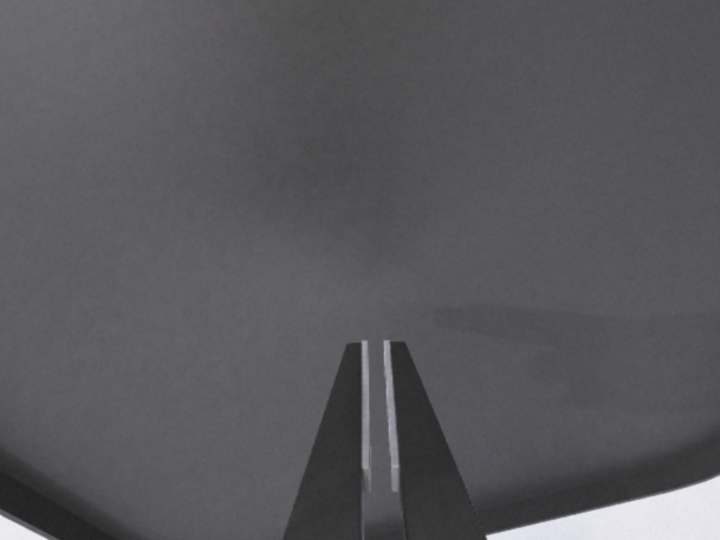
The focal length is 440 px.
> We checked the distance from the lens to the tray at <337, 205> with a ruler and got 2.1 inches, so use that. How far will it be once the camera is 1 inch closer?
1.1 inches
